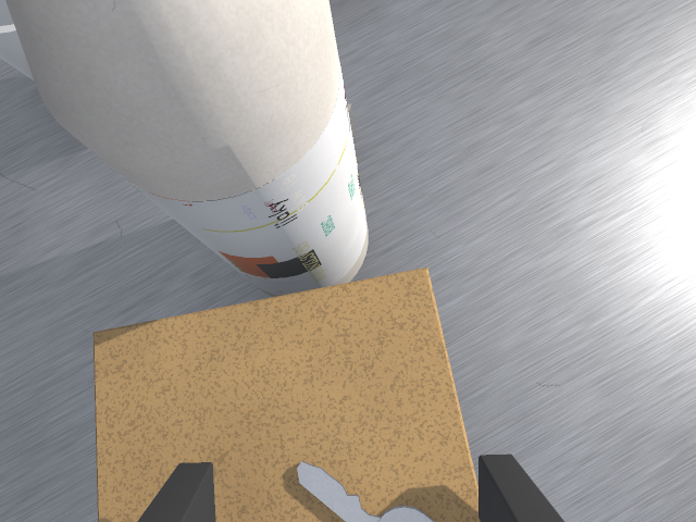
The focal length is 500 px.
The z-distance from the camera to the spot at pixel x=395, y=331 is 0.152 m.
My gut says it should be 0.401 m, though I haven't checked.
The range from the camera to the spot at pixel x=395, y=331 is 0.152 m.
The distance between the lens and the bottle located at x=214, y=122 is 0.086 m.
